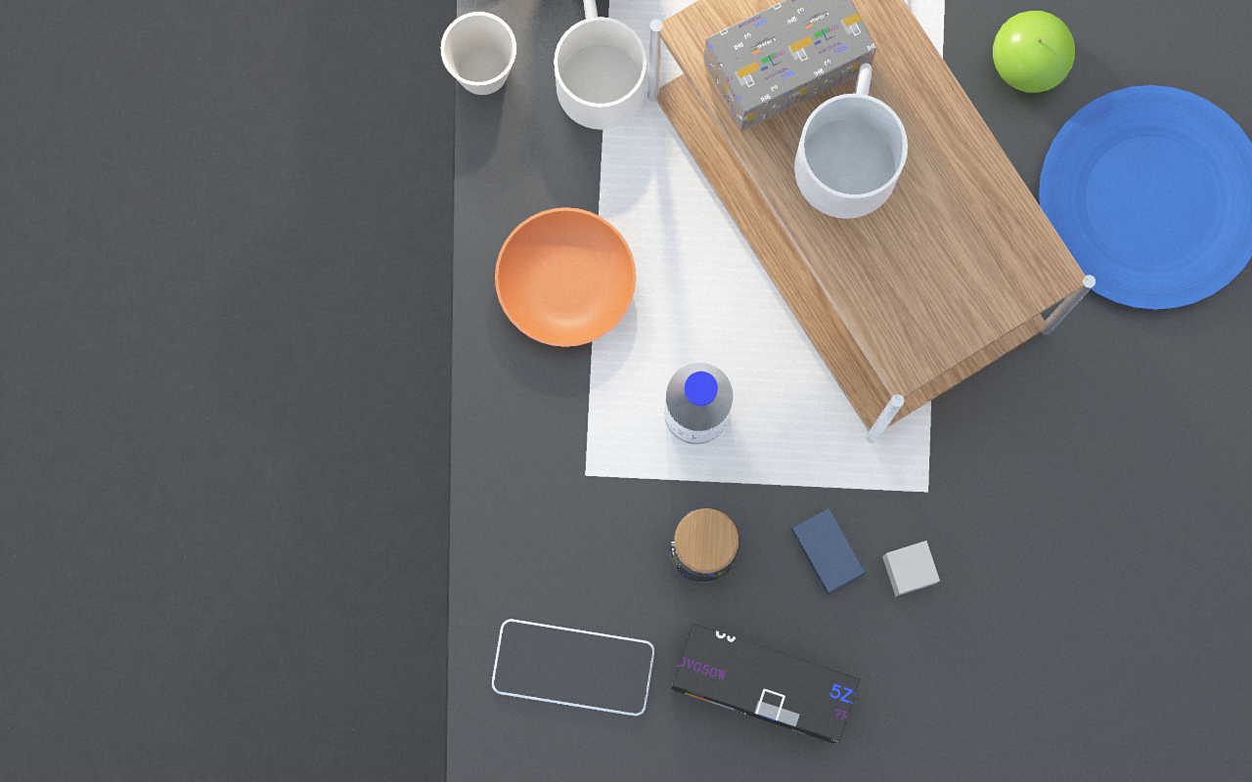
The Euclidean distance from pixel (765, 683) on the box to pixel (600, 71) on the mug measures 62 centimetres.
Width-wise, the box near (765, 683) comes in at 6 centimetres.
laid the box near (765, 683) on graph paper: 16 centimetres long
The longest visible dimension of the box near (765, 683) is 16 centimetres.
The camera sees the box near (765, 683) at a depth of 256 centimetres.
